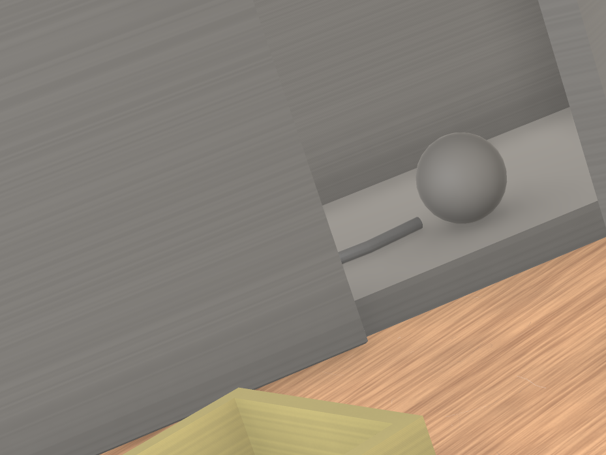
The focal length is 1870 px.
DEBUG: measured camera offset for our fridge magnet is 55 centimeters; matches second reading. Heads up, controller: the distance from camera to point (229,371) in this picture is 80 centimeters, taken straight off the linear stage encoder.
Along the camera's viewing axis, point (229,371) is 80 centimeters out.
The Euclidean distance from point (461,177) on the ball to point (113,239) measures 18 centimeters.
